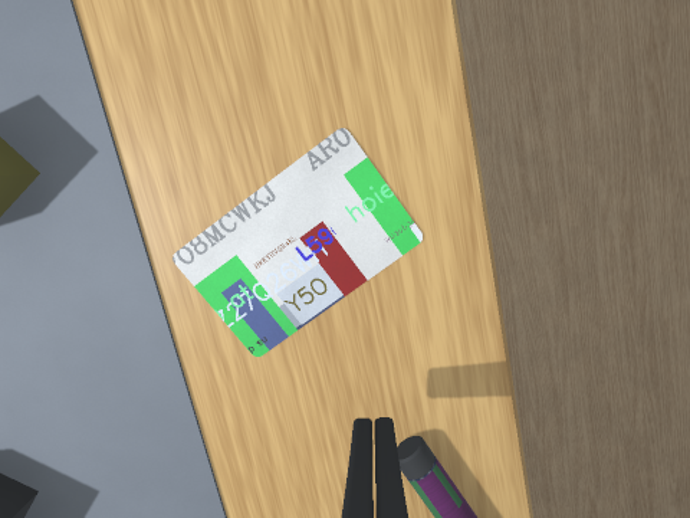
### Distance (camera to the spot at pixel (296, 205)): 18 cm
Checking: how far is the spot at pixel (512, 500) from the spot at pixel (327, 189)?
15.2 cm

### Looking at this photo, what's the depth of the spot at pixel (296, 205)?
It's 18 cm.

